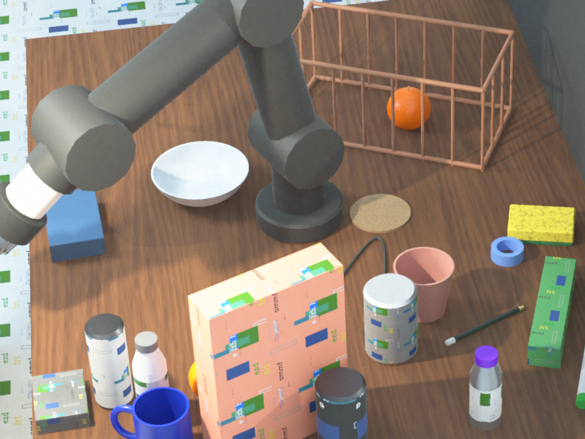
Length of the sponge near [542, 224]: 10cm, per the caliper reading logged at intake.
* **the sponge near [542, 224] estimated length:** 10cm
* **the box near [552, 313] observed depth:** 271cm
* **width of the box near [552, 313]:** 5cm
